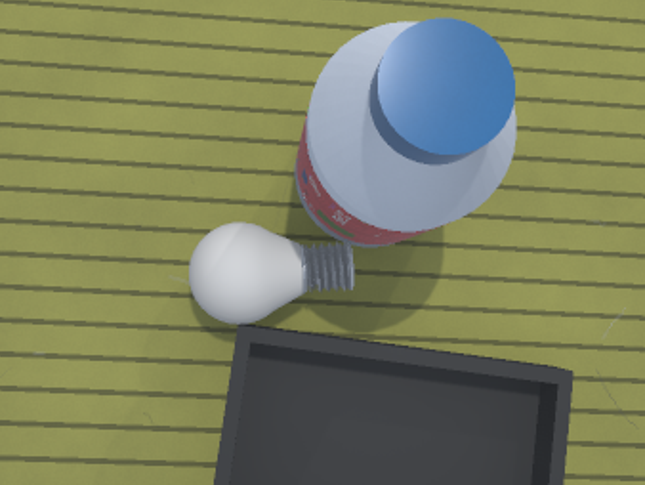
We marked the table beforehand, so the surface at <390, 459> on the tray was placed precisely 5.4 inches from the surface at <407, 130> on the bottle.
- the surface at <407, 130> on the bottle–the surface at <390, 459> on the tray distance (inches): 5.4
